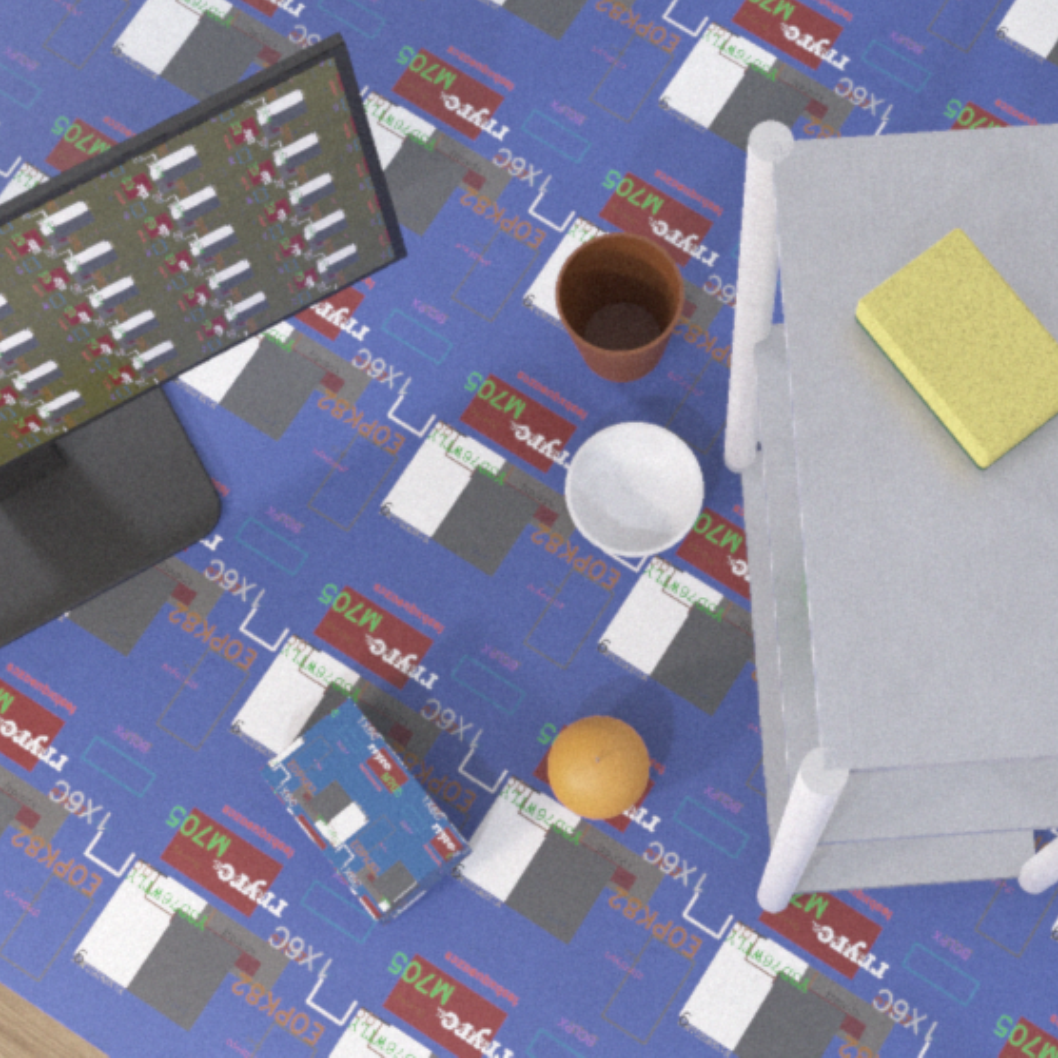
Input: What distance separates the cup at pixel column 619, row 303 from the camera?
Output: Maybe 6.3 ft.
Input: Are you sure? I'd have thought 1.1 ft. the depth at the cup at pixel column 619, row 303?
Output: It's roughly 6.3 ft from the lens.
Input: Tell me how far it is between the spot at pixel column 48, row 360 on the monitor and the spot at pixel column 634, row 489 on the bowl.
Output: It comes to 1.4 ft.
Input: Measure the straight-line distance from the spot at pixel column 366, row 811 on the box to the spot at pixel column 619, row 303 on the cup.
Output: I get 1.3 ft.
